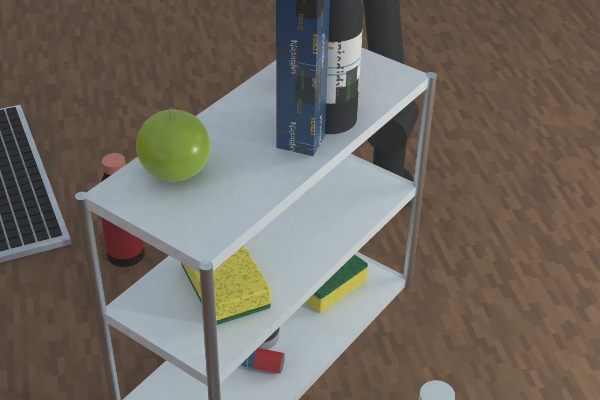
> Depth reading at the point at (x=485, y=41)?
189.1 cm
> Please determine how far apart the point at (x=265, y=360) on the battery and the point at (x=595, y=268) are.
50.6 cm
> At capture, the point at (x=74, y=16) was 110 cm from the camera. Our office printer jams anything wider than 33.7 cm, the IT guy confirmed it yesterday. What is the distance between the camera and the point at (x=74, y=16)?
110 cm
